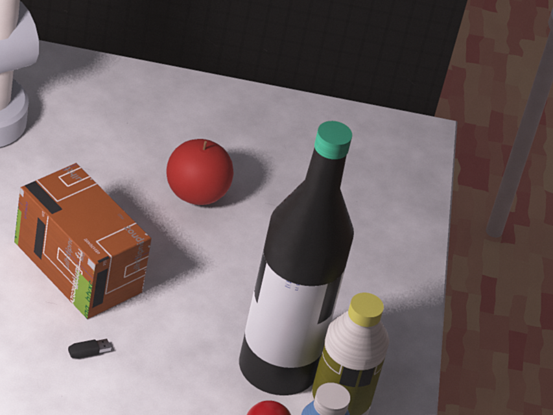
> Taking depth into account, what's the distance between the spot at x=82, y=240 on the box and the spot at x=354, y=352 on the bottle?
0.9 feet
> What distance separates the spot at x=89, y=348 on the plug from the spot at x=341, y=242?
0.9 feet
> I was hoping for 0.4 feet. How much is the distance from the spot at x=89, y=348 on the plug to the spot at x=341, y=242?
0.9 feet
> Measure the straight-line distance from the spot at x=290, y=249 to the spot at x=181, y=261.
0.8 feet
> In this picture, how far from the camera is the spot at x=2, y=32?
6.9 feet
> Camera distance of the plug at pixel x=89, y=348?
6.6 feet
